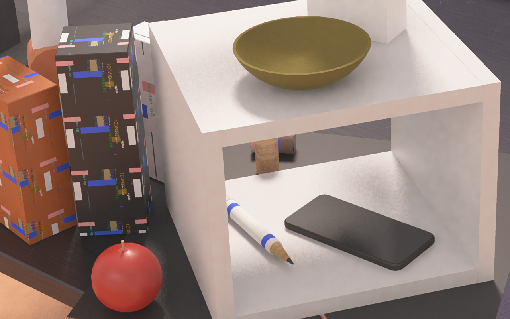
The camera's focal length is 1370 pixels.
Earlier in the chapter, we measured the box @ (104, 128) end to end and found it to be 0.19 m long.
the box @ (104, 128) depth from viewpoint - 1.19 m
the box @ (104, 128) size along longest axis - 0.19 m
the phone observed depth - 1.18 m
